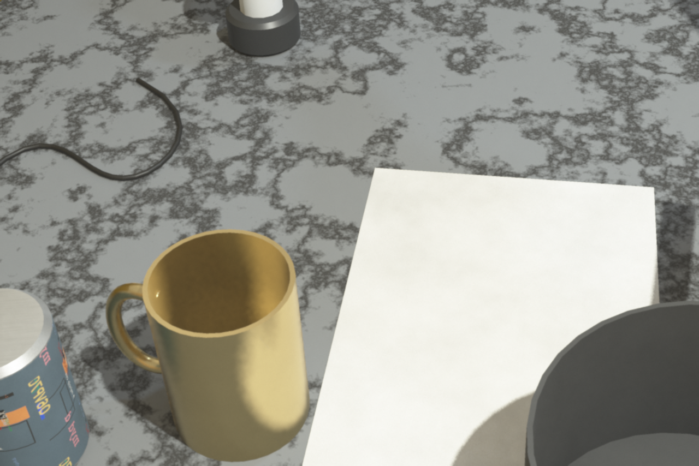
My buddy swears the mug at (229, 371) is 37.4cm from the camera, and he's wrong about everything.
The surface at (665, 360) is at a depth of 63.3cm.
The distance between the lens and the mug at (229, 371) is 62.5cm.
